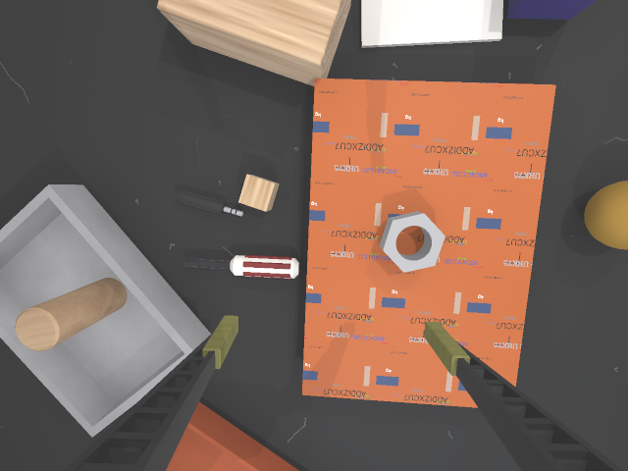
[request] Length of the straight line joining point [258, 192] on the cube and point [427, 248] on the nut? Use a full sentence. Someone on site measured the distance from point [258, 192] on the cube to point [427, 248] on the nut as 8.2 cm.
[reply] A string stretched from point [258, 192] on the cube to point [427, 248] on the nut would measure 8.2 cm.
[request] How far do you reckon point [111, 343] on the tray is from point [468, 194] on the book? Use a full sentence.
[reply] Measured in 3D, the distance from point [111, 343] on the tray to point [468, 194] on the book is 20.3 cm.
